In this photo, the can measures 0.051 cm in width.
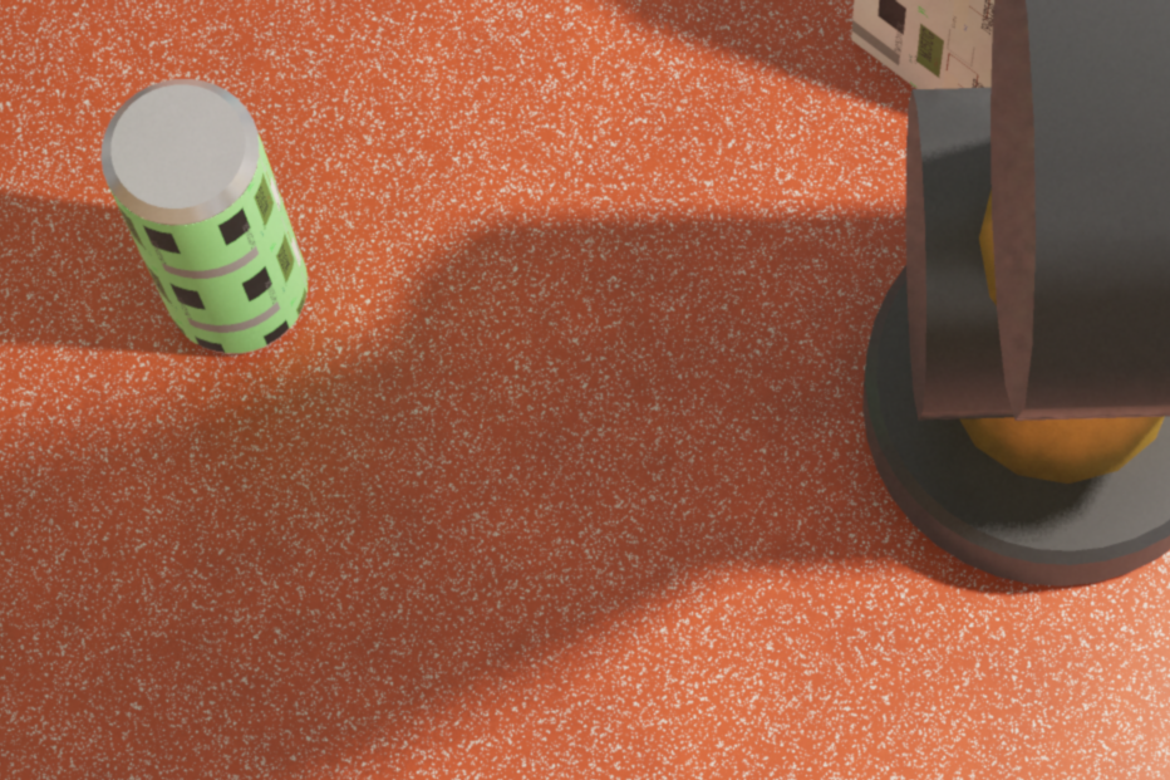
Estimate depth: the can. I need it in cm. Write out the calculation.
0.051 cm can't be right, so I'll go by the picture.
True size ≈ 5.1 cm
Opposite edges: (136, 242), (278, 190)
Apparent size = √((278 - 136)² + (242 - 190)²) = 151 px
Focal length ≈ 3270 px
Distance from the camera = focal length · true size / apparent size = 3270 · 5.1 / 151 = 110.4 cm
